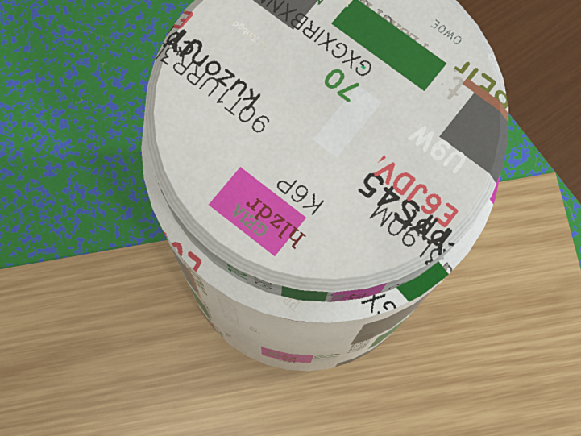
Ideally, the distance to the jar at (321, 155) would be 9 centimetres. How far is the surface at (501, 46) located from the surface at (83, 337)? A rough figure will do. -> ~104 centimetres
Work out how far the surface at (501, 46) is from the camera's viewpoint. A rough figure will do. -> ~124 centimetres
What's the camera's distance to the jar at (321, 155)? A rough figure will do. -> ~17 centimetres
